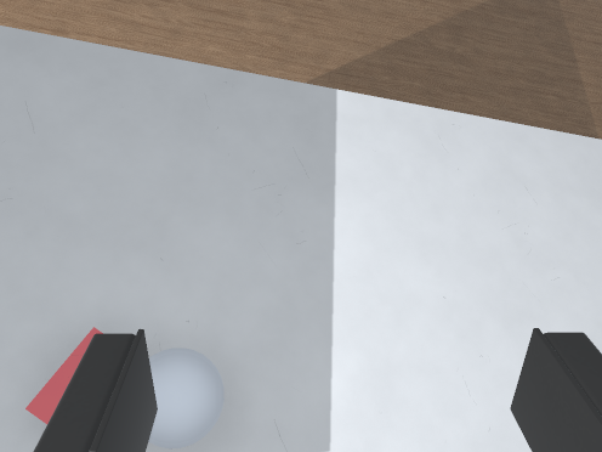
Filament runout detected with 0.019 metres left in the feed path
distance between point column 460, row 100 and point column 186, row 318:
1.484 metres
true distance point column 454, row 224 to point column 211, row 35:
1.269 metres
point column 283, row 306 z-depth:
0.424 metres
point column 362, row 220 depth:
0.481 metres
